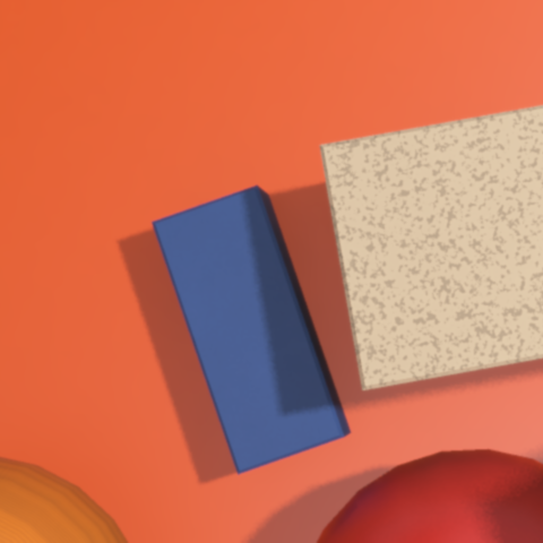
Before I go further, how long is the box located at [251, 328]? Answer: I'd put the box located at [251, 328] at 6 centimeters.
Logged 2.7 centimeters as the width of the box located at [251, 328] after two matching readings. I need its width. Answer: You said it's 2.7 centimeters.
